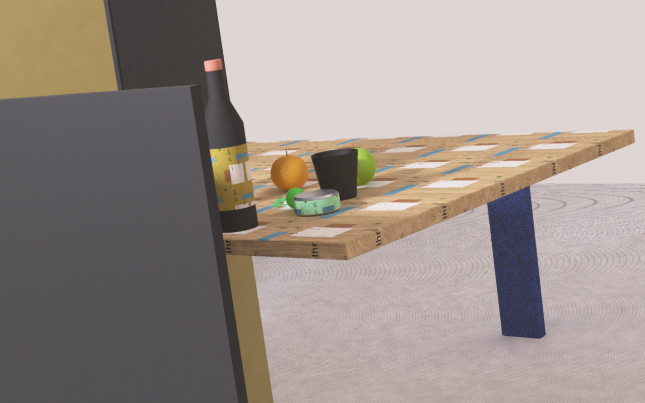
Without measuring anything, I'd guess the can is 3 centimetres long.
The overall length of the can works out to 8 centimetres.
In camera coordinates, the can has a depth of 229 centimetres.
